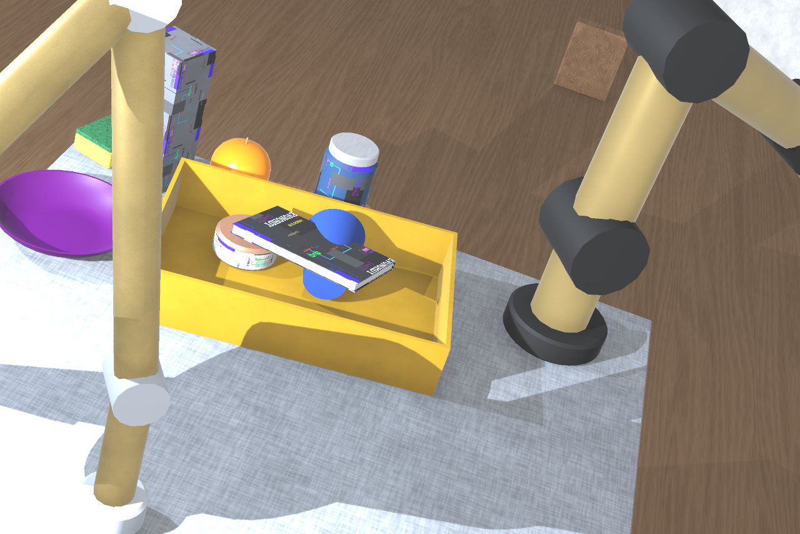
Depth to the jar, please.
Approximately 171 centimetres
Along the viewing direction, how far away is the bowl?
Approximately 163 centimetres
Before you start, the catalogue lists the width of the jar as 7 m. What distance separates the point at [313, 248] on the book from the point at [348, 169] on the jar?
Approximately 18 centimetres
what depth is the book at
Approximately 157 centimetres
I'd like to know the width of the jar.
I think there's been a mix-up: it looks like 7 centimetres, not 7 m.
